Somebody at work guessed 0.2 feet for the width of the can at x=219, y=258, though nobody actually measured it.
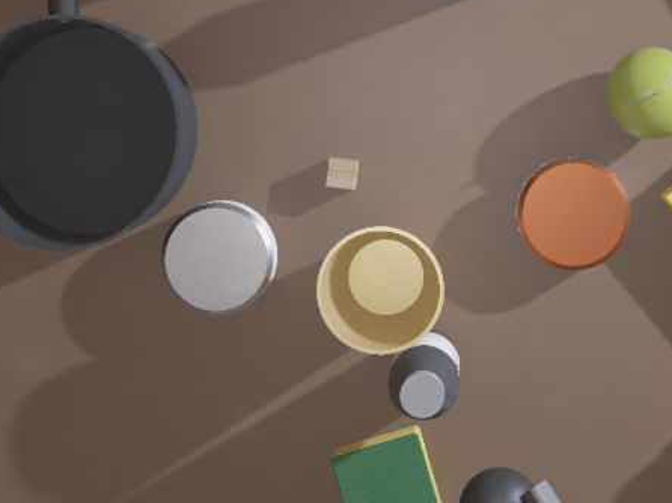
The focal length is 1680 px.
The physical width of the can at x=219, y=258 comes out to 0.3 feet.
